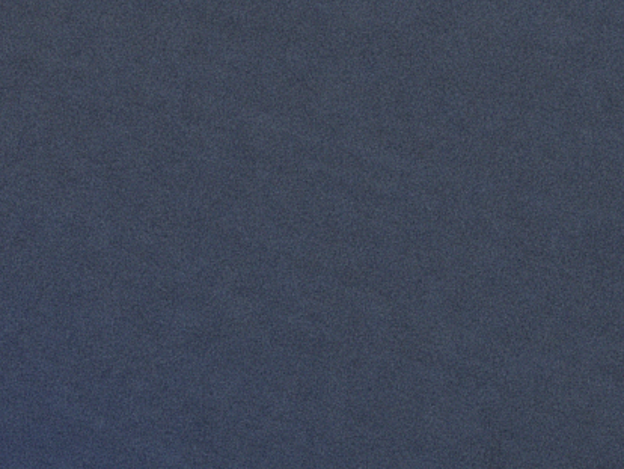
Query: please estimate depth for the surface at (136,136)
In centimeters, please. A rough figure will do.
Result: 28 centimetres
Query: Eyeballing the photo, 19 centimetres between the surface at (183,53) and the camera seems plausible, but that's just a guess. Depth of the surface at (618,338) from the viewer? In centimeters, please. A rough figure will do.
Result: 23 centimetres
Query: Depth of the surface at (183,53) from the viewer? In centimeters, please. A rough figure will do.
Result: 27 centimetres
